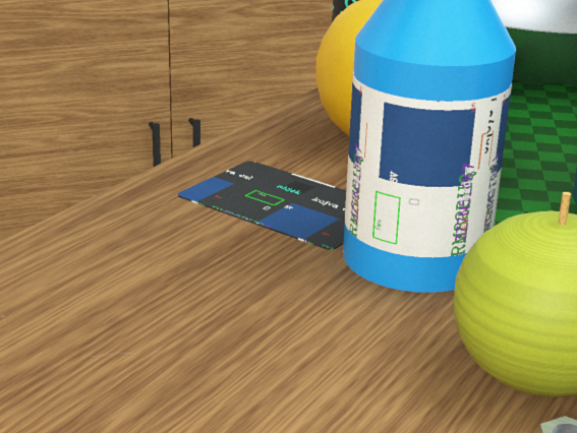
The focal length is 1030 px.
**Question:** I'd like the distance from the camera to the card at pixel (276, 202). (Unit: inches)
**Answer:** 18.2

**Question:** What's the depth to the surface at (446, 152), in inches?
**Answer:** 14.4

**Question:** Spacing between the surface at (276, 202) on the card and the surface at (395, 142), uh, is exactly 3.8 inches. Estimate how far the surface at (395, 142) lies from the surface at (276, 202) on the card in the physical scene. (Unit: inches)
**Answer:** 3.8

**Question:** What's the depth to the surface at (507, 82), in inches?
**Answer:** 13.5

